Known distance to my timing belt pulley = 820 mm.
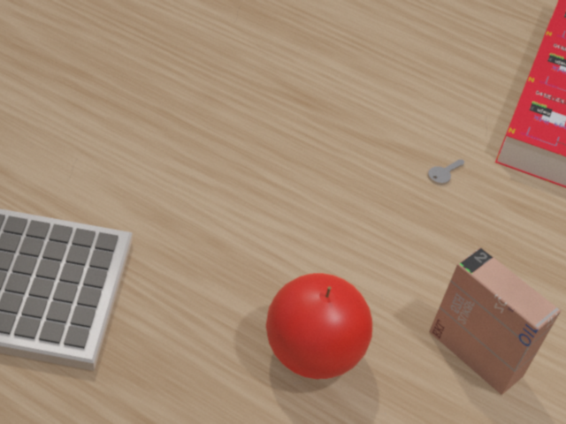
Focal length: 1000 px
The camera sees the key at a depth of 907 mm.
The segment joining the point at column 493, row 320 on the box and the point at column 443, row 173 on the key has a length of 214 mm.
